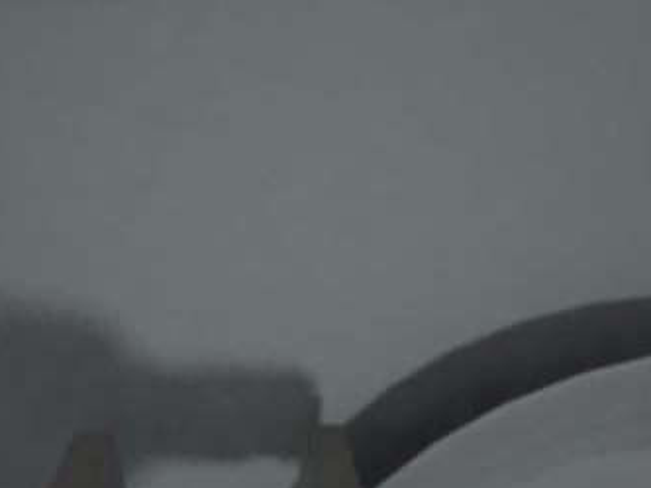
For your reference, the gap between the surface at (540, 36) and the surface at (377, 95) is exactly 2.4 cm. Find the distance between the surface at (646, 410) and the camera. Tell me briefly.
That's 10.2 cm.
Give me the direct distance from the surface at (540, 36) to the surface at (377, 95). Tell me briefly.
I get 2.4 cm.
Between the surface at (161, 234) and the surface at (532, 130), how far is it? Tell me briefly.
It comes to 6 cm.
